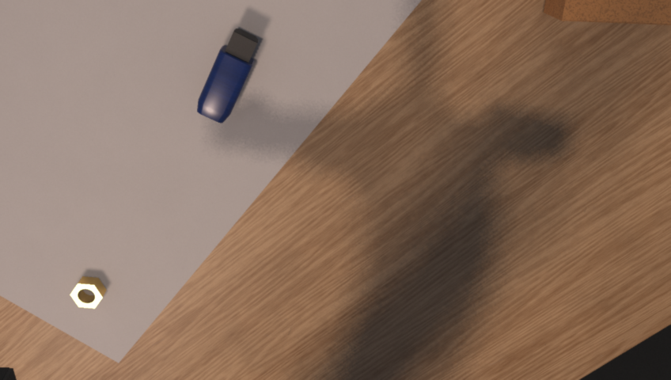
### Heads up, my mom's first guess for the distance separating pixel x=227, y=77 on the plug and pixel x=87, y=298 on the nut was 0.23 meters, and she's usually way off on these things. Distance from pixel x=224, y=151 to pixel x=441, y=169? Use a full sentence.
In the real scene, pixel x=441, y=169 and pixel x=224, y=151 are separated by 0.121 meters, point to point.

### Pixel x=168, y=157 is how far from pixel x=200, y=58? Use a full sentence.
The straight-line distance between pixel x=200, y=58 and pixel x=168, y=157 is 0.058 meters.

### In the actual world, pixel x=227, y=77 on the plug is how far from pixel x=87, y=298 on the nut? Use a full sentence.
From pixel x=227, y=77 on the plug to pixel x=87, y=298 on the nut it is 0.165 meters.

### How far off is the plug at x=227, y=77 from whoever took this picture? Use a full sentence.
The plug at x=227, y=77 is at a depth of 0.316 meters.

